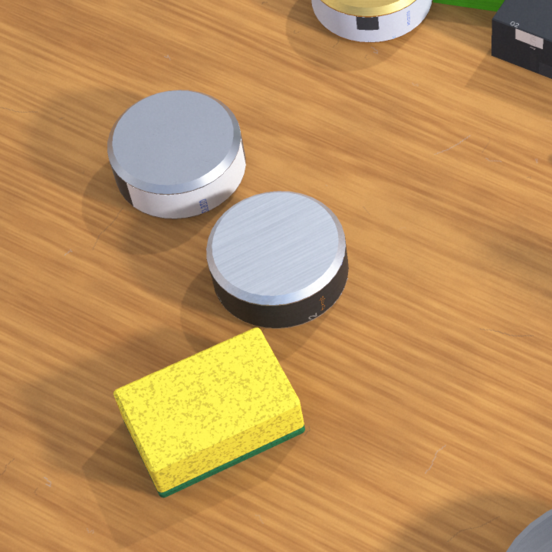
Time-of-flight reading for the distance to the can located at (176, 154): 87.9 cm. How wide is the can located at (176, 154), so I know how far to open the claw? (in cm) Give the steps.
Depth = 87.9 cm (given)
Opposite edges: (111, 167), (243, 141)
Size in pixels = √((243 - 111)² + (167 - 141)²) = 135 px
Focal length ≈ 1600 px
True size = depth × size in pixels / focal length = 87.9 × 135 / 1600 = 7.4 cm
